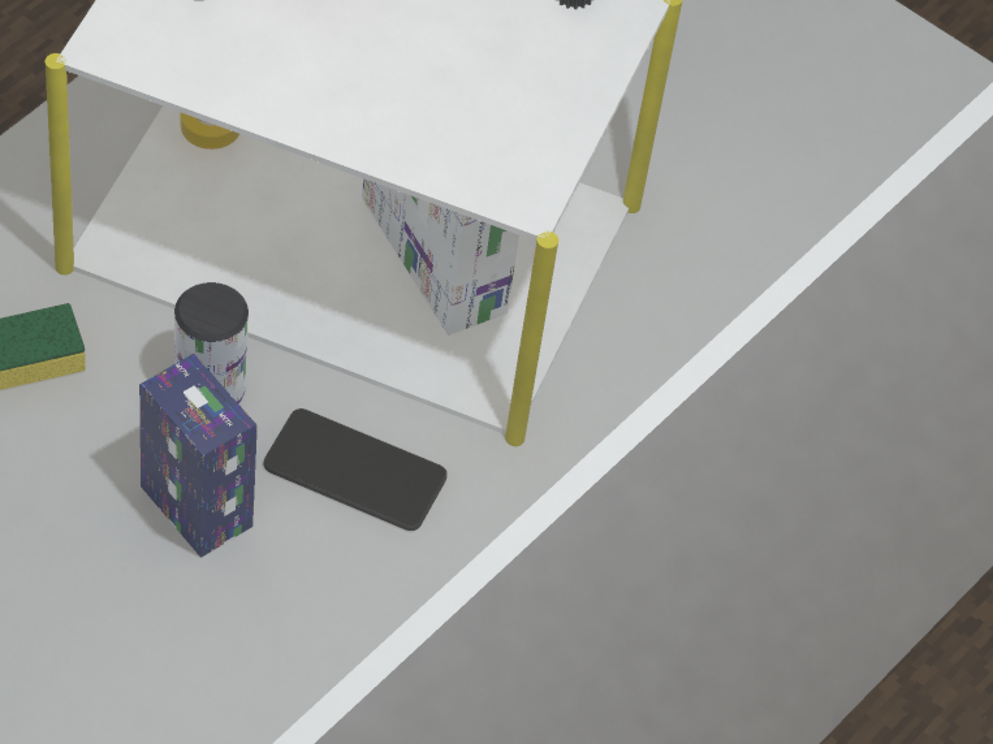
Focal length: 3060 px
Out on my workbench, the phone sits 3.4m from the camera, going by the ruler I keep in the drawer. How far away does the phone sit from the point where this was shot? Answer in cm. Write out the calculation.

Distance from the camera = 340.0 cm (given)
So the depth is 340.0 cm.
